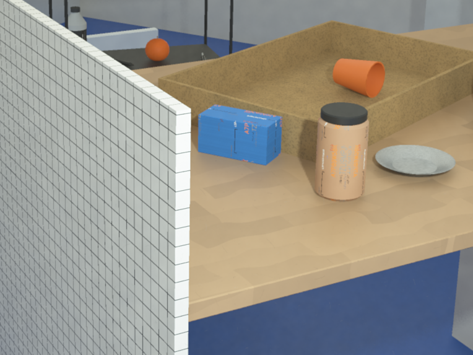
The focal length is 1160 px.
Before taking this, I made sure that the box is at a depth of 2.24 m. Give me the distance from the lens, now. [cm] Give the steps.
Depth = 224.0 cm (your figure)
There's nothing to calculate: the depth is 224.0 cm.
